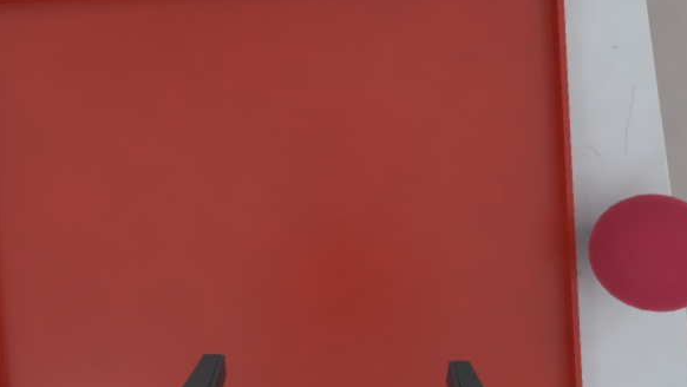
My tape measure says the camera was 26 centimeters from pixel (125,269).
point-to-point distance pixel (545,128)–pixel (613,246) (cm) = 6.7
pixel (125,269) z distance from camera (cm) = 26
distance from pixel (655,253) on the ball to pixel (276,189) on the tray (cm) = 17.4
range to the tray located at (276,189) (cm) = 25.7
